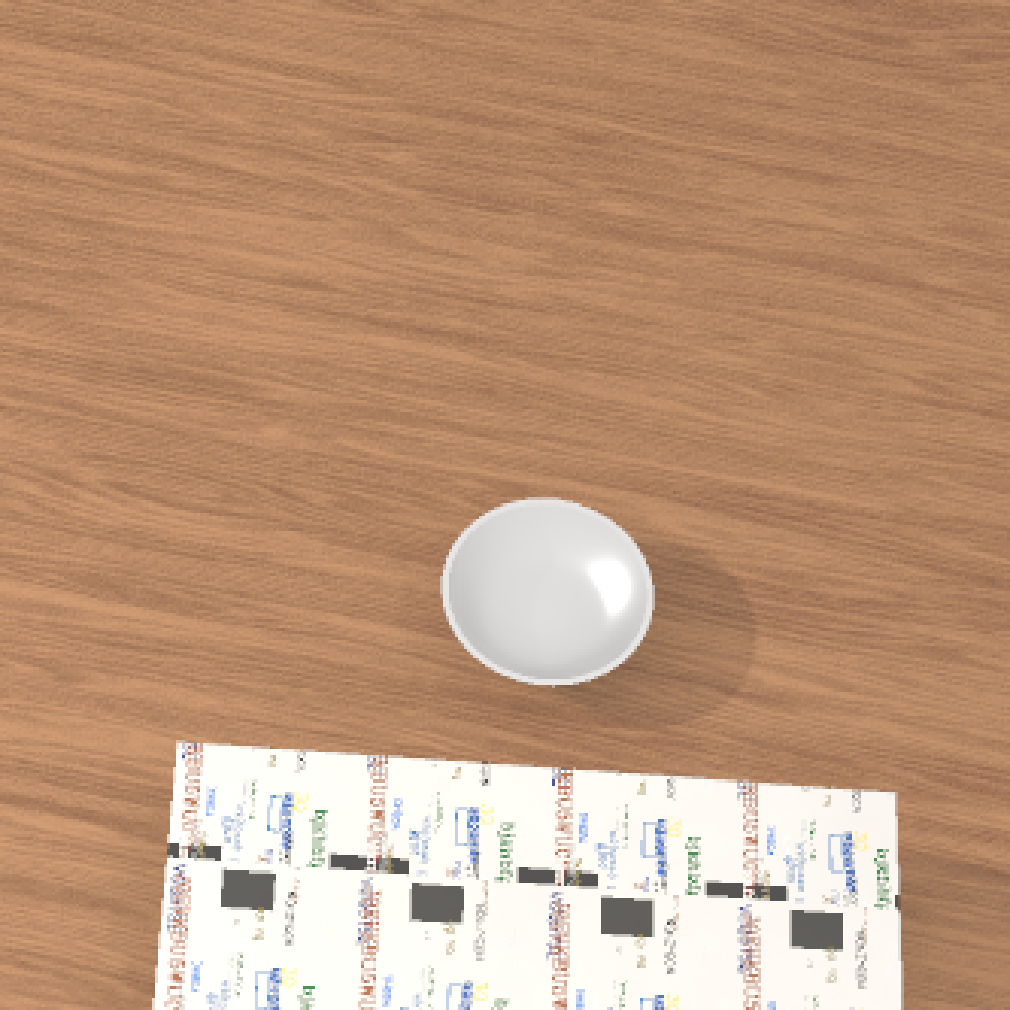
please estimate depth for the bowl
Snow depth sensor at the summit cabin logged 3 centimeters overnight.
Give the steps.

Real size ≈ 9.3 cm
Endpoints: (444, 591), (653, 591)
Apparent size = 653 − 444 = 209 px
Focal length ≈ 2770 px
Distance from the camera = focal length × real size ÷ apparent size = 2770 × 9.3 ÷ 209 = 123.3 cm
